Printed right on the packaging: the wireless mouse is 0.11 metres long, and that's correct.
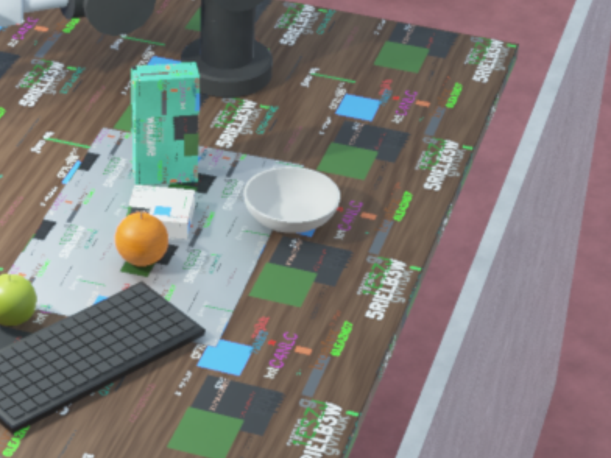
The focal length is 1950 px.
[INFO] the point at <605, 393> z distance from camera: 3.5 metres
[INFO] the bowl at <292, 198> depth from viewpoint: 2.74 metres
